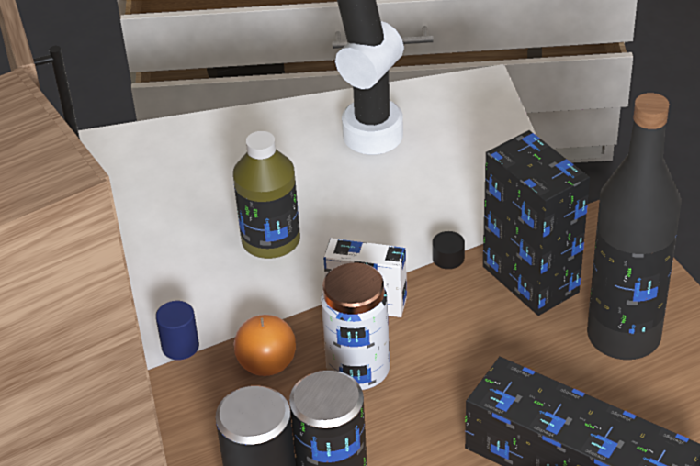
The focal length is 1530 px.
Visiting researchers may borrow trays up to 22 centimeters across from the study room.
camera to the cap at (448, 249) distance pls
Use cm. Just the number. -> 162.7
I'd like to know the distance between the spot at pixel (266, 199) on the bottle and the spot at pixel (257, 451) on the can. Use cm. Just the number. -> 35
